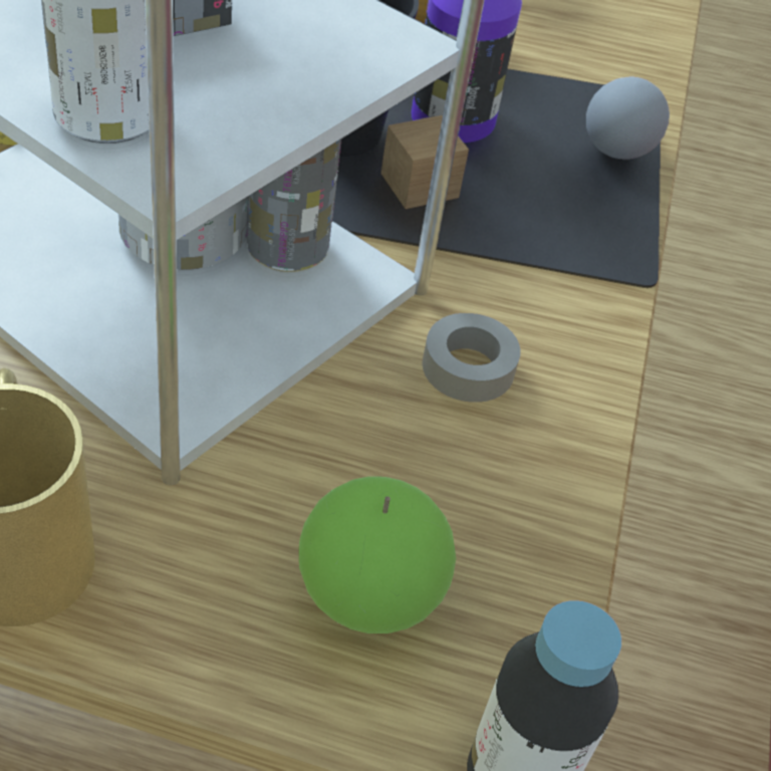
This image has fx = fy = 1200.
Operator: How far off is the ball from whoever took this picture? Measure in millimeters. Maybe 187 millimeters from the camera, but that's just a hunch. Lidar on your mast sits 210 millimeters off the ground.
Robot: 825 millimeters
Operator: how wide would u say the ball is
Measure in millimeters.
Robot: 55 millimeters
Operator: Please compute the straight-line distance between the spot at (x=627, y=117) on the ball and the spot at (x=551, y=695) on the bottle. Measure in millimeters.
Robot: 490 millimeters
